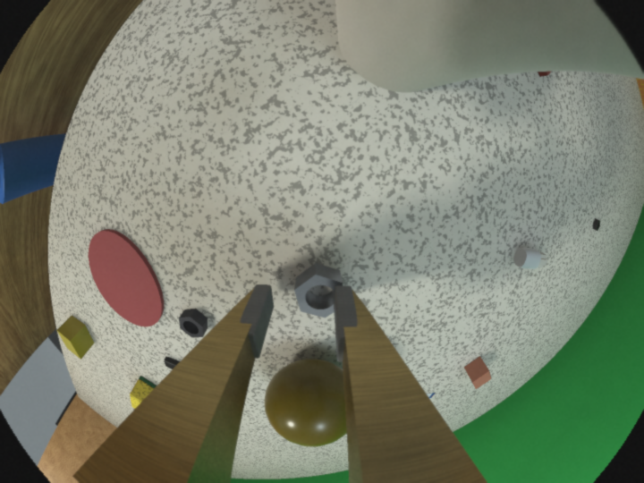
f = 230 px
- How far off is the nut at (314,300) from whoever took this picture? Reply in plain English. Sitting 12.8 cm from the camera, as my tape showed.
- The scene depth at the nut at (314,300) is 12.8 cm.
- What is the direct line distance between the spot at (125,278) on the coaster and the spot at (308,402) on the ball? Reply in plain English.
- Going straight from the spot at (125,278) on the coaster to the spot at (308,402) on the ball covers 15.6 cm.
